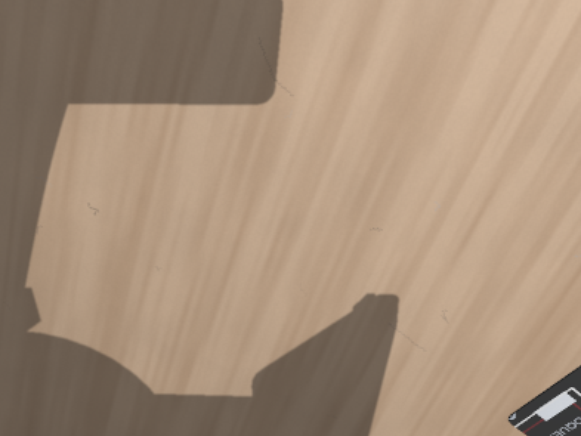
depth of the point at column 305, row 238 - 18.1 cm
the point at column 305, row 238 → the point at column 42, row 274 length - 9.2 cm
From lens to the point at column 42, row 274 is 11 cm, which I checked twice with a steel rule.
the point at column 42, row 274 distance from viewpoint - 11 cm
